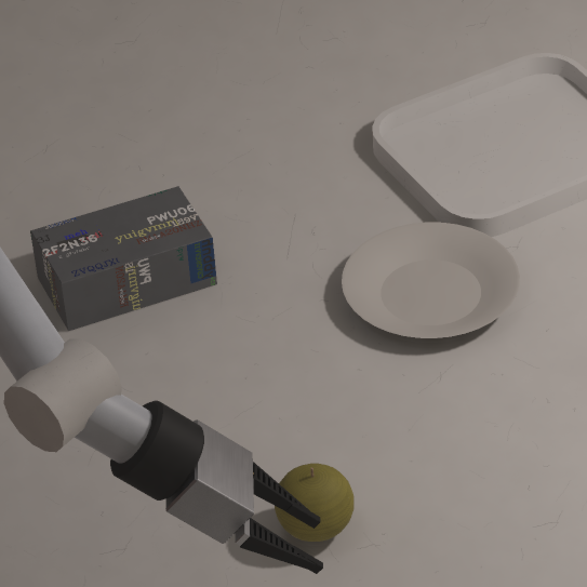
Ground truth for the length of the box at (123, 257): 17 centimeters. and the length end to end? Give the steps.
Real size = 17.0 cm, as given
No estimate is needed, so the answer is 17.0 cm.
